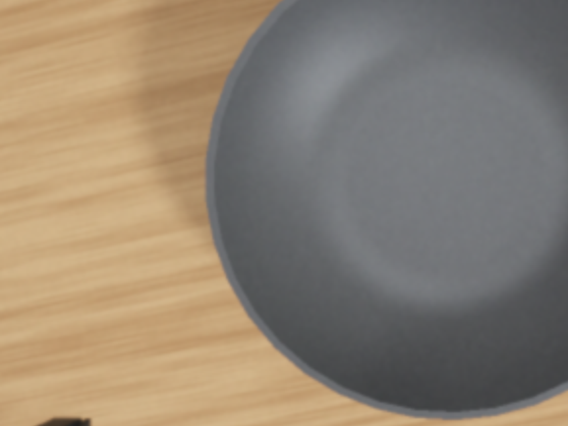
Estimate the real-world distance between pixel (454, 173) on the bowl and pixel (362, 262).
Somewhere around 4.7 centimetres.
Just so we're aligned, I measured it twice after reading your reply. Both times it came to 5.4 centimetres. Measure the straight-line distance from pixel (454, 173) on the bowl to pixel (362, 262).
From what you told me, 5.4 centimetres.
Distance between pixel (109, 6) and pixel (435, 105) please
It comes to 14 centimetres.
